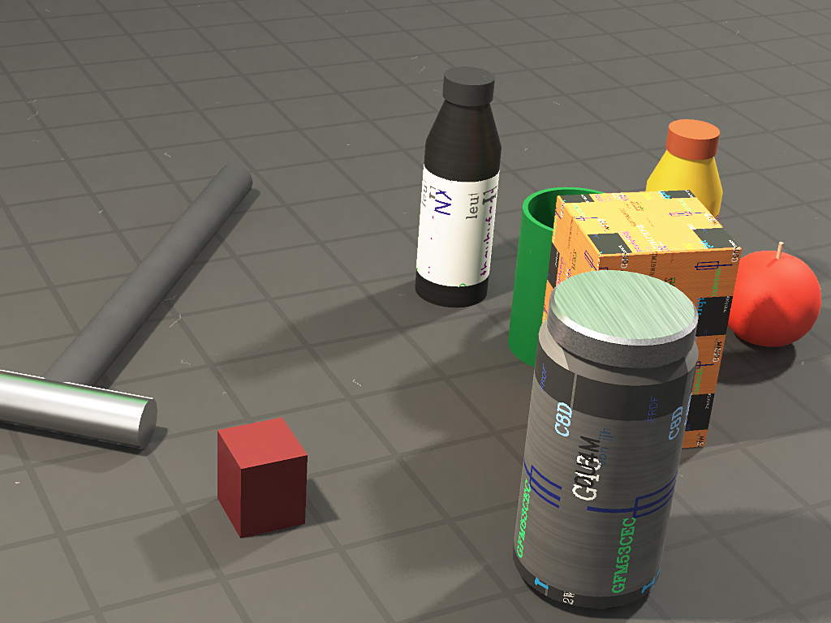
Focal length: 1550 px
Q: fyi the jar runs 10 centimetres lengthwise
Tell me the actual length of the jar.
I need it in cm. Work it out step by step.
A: Real size: about 10.0 cm, as given
No estimate is needed, so the answer is 10.0 cm.
